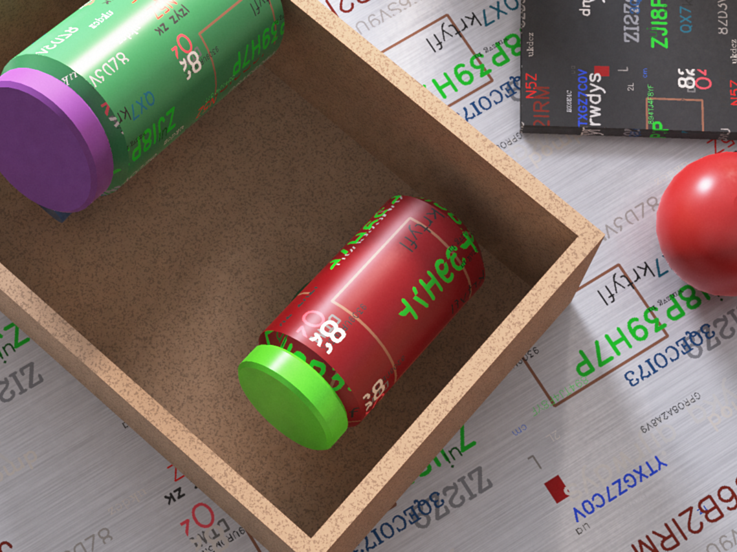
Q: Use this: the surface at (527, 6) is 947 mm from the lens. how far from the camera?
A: 947 mm.
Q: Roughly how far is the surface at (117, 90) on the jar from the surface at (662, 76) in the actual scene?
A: About 327 mm.
